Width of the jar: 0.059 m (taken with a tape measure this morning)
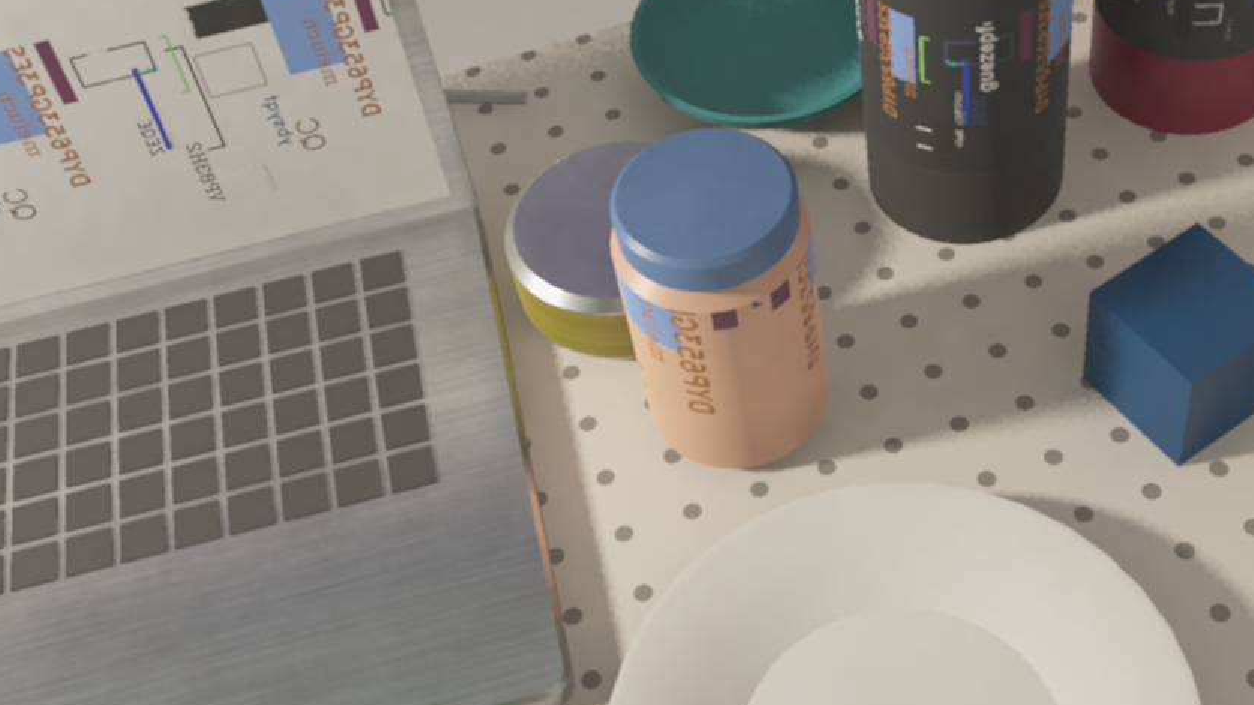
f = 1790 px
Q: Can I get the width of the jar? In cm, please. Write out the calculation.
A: Physical size = 5.9 cm (as stated)
Answer: 5.9 cm
